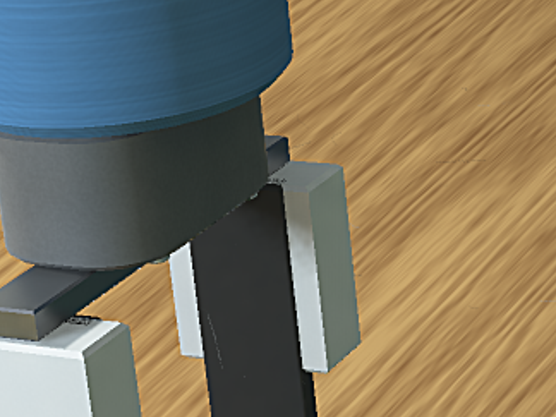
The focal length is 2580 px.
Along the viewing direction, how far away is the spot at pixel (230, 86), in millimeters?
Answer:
Roughly 463 mm.
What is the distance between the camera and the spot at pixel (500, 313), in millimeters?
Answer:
Approximately 966 mm.
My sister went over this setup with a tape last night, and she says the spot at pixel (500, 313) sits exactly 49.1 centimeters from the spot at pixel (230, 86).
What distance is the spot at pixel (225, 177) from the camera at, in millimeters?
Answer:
It's 466 mm away.
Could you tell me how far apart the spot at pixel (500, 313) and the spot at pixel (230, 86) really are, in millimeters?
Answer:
I'll go with the given 491 mm.
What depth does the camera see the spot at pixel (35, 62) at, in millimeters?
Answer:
It's 435 mm away.
